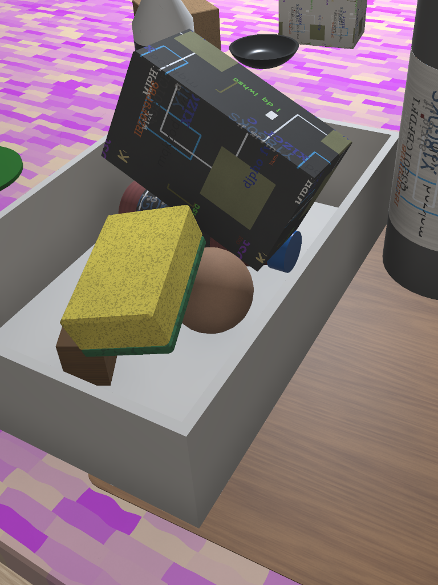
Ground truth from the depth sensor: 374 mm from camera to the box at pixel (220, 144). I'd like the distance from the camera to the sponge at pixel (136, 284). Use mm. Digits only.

353

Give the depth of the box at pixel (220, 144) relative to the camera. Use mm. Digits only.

374

